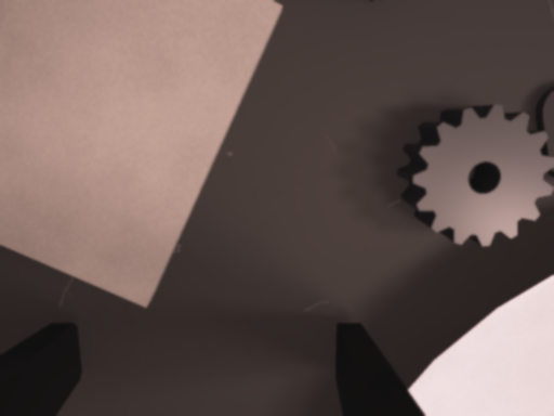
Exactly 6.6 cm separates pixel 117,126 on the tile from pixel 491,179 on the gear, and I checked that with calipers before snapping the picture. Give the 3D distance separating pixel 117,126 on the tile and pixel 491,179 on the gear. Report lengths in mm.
Between pixel 117,126 on the tile and pixel 491,179 on the gear, the distance is 66 mm.

